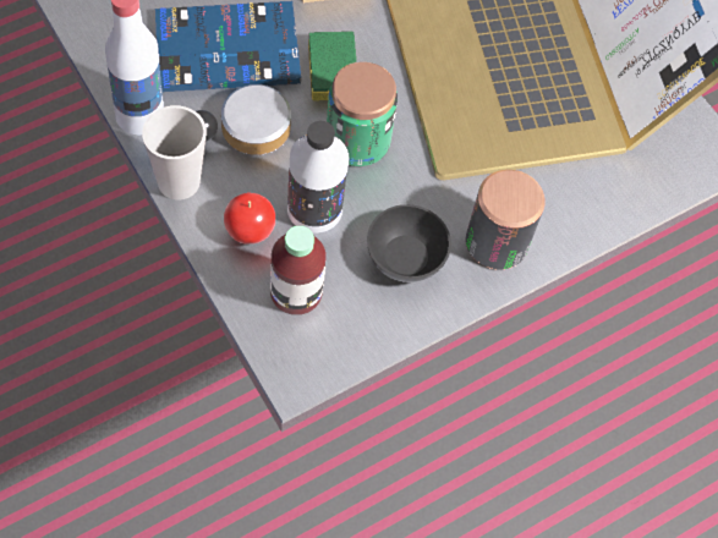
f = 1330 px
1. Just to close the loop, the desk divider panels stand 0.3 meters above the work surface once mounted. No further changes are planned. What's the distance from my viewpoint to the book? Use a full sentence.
The camera is separated from the book by 1.69 meters.
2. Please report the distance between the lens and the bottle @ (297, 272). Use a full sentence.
The range from the camera to the bottle @ (297, 272) is 1.43 meters.
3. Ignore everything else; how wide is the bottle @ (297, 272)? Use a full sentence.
The width of the bottle @ (297, 272) is 0.06 meters.
